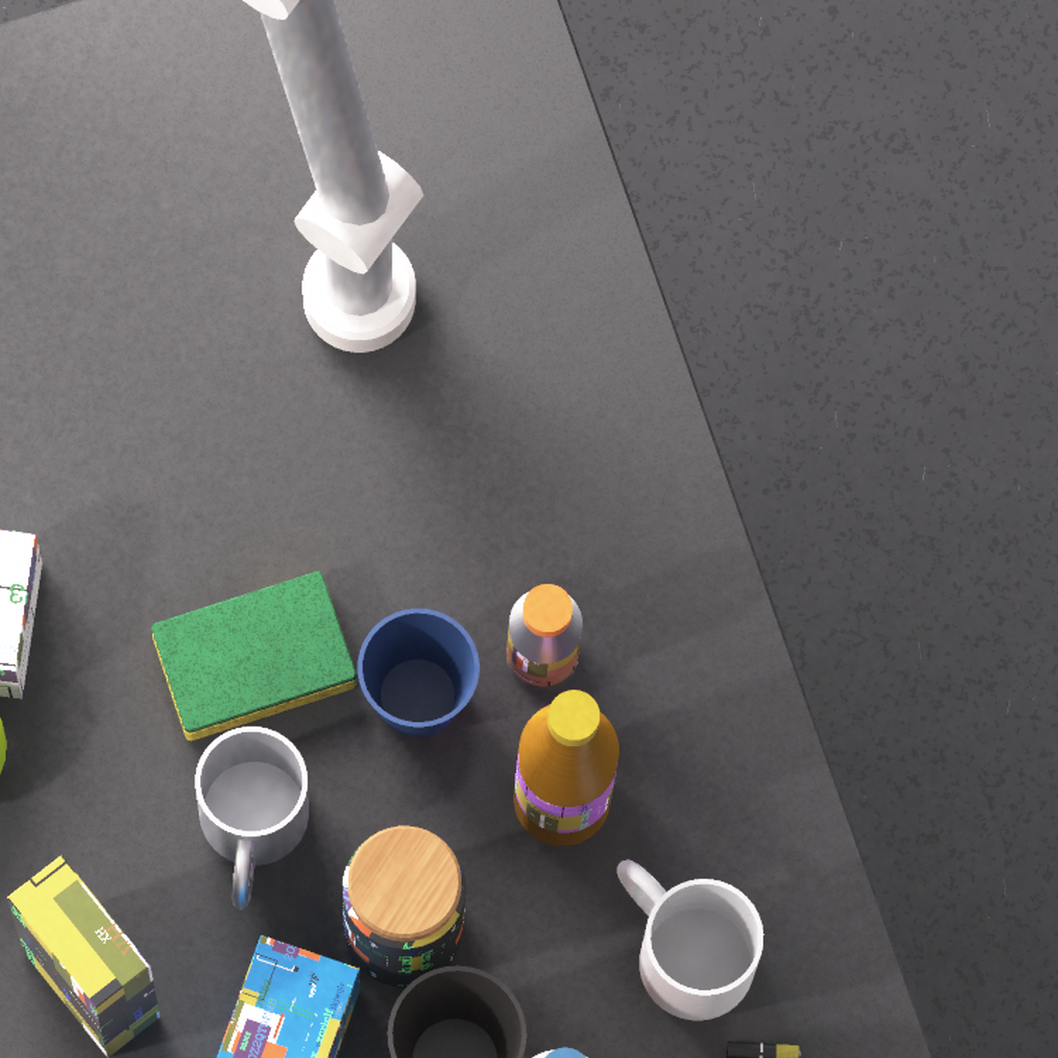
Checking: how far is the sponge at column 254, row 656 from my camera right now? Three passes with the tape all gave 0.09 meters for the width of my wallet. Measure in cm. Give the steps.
Actual size ≈ 7.7 cm
Edge pixels: (235, 597), (273, 714)
Size in the image = √((273 − 235)² + (714 − 597)²) = 123 px
Focal length ≈ 6050 px
Distance = focal length × actual size ÷ size in the image = 6050 × 7.7 ÷ 123 = 378.7 cm
